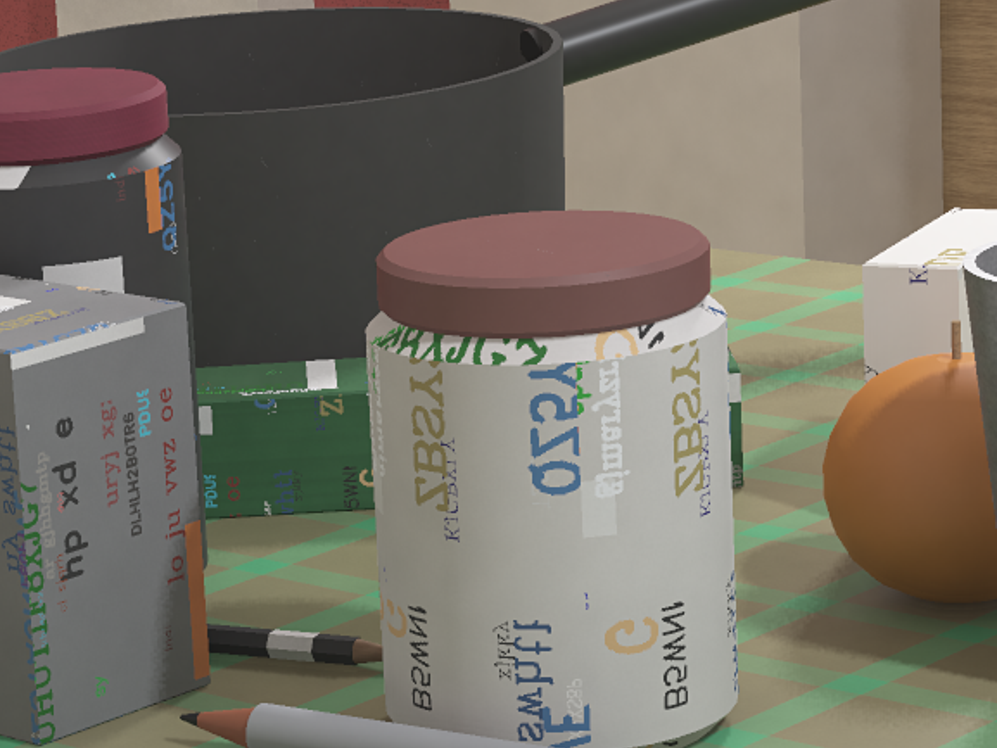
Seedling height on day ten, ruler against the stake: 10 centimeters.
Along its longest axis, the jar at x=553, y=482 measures 14 centimeters.
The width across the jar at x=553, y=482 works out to 9 centimeters.
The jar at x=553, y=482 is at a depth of 104 centimeters.
